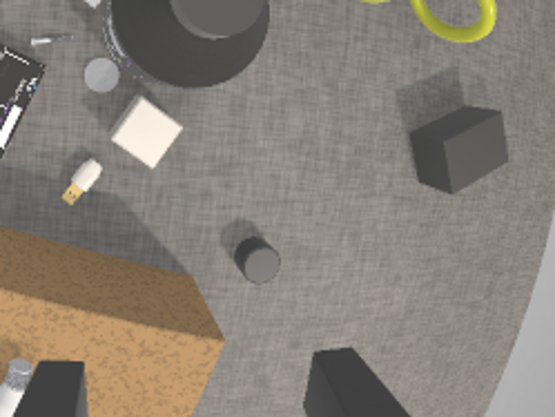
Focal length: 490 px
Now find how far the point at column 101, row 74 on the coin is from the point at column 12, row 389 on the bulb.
~18.3 centimeters
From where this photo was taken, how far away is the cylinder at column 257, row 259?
~31.5 centimeters
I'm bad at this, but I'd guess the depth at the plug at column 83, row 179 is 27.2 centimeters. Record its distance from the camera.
~26.8 centimeters
